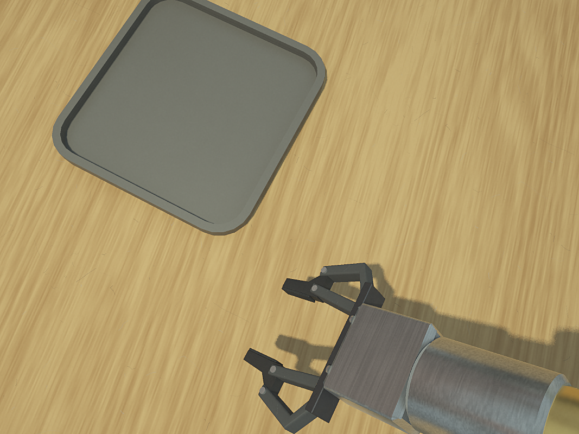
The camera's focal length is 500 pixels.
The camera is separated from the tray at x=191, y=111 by 19.6 inches.
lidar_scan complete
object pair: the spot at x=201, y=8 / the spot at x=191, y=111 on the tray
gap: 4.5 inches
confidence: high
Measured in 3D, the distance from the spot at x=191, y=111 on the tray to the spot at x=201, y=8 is 4.5 inches.
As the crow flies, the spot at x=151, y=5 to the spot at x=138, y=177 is 7.3 inches.
